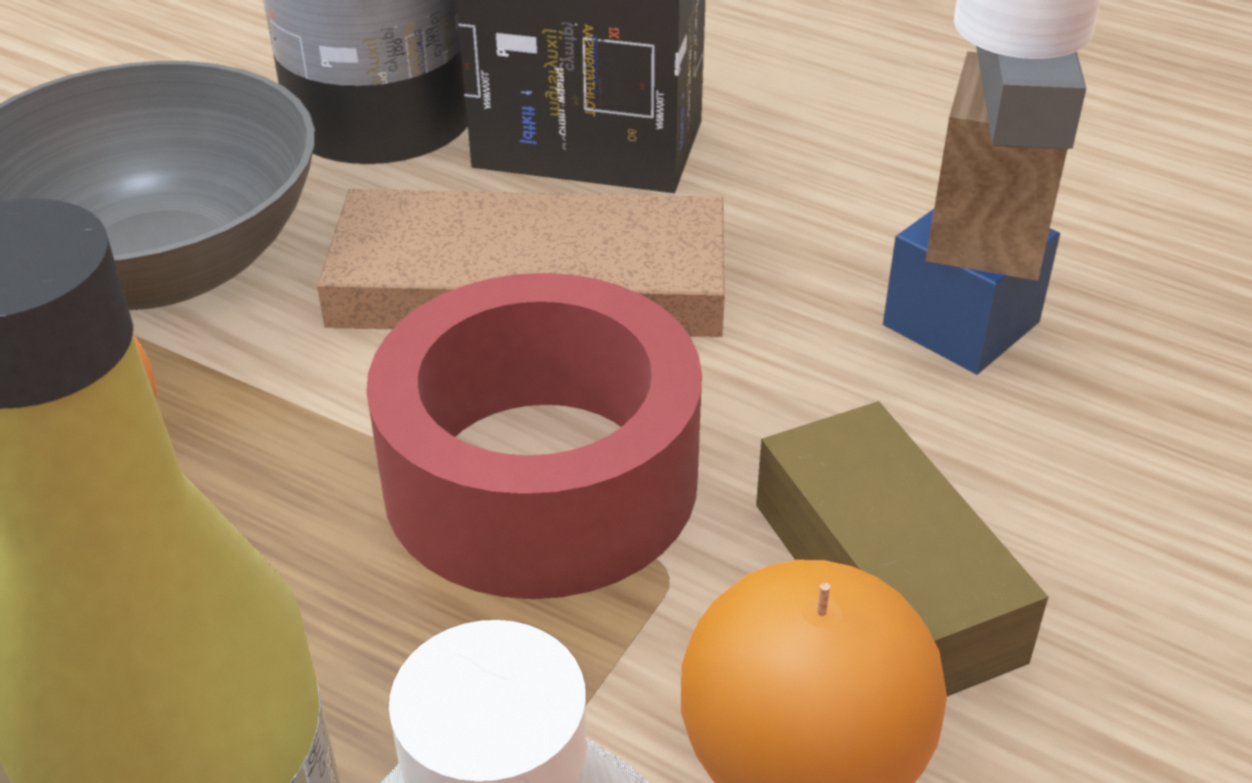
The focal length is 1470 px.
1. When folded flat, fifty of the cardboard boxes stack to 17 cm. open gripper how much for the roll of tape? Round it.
10 cm
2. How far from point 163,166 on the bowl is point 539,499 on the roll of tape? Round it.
29 cm
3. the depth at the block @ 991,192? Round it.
50 cm
